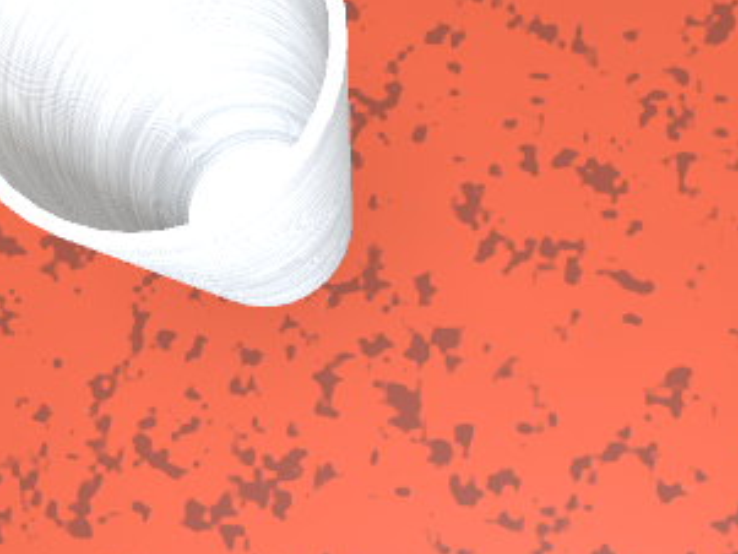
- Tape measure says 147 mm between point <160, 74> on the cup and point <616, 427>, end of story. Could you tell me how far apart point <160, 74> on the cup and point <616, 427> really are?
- 147 mm.
